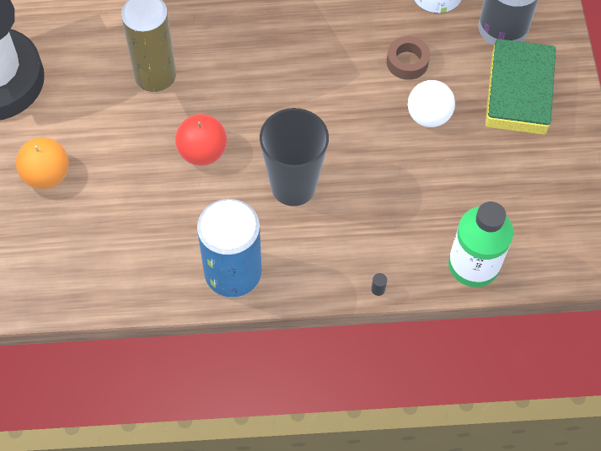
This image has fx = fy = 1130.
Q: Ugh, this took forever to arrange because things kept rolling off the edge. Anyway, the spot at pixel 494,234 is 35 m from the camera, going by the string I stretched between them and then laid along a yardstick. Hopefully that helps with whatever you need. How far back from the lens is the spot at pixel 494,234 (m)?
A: 35 m can't be right. It looks like about 1.201 m.
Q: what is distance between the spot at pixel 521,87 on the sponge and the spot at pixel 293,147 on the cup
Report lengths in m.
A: 0.293 m.
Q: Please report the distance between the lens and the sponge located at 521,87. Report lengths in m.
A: 1.379 m.
